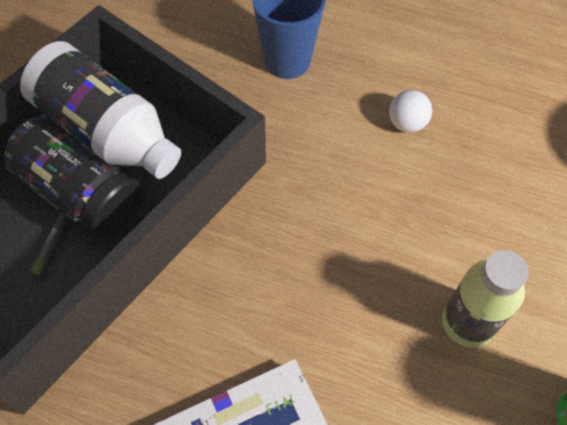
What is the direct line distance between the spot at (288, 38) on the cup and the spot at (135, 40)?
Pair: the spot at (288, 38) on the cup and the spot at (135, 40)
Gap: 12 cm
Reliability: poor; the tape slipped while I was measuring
Around 13.8 cm.
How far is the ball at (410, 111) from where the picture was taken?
Roughly 65.4 cm.
